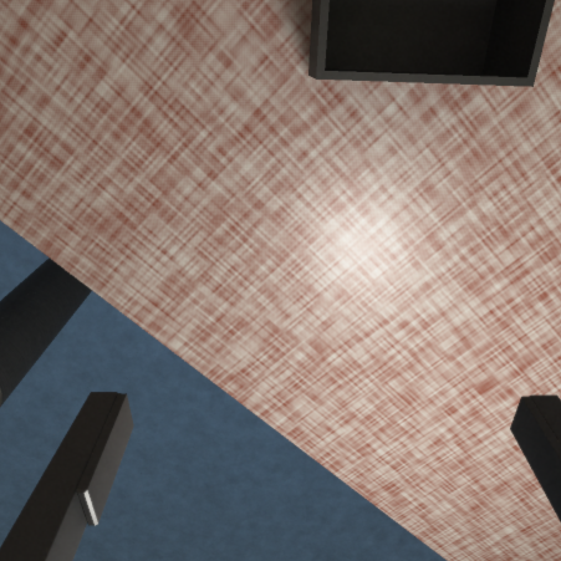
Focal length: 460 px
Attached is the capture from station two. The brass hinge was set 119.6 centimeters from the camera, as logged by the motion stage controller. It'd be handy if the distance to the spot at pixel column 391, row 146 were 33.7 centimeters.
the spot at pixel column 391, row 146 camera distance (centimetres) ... 43.1
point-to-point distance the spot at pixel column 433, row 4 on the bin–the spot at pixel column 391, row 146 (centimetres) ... 11.7
